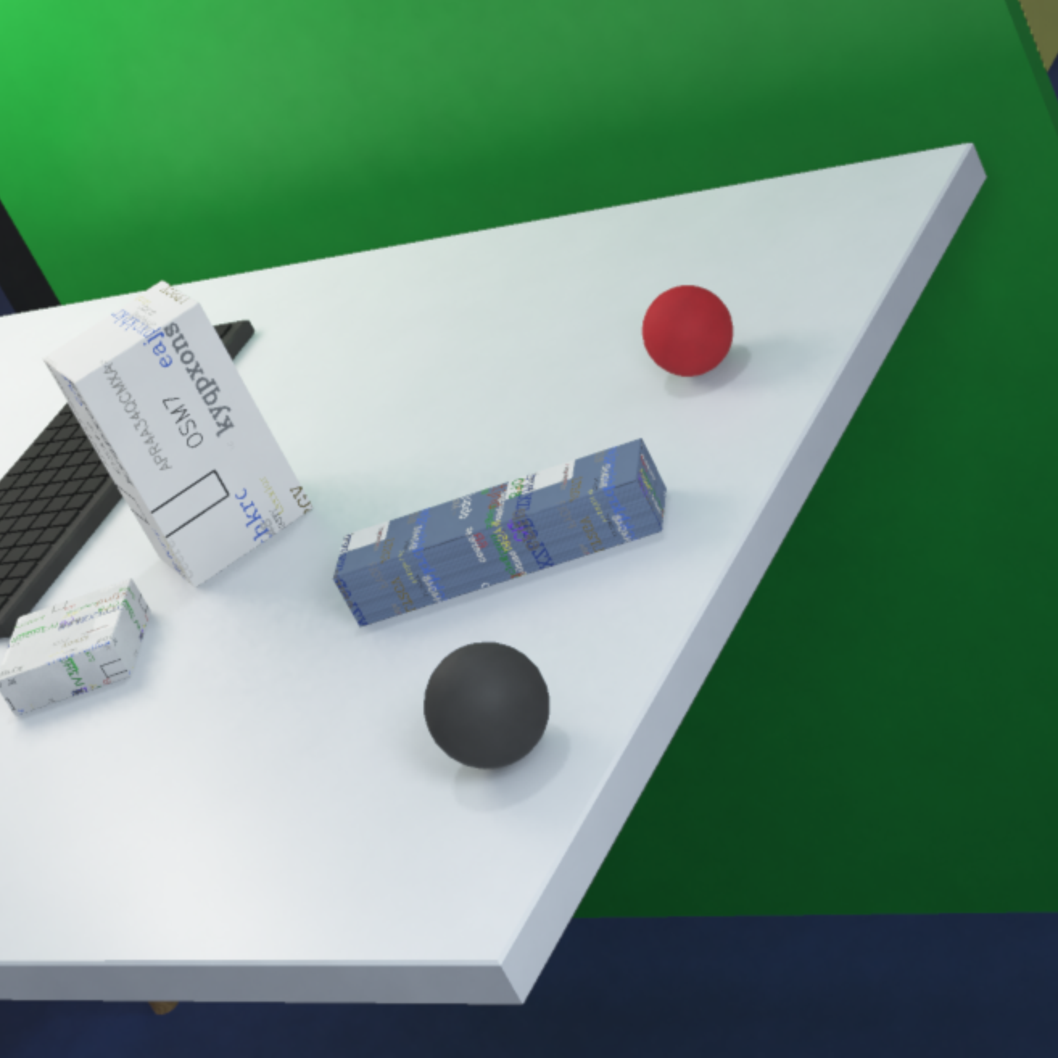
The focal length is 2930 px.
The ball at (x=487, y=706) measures 0.06 metres across.
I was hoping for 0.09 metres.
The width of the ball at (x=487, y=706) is 0.06 metres.
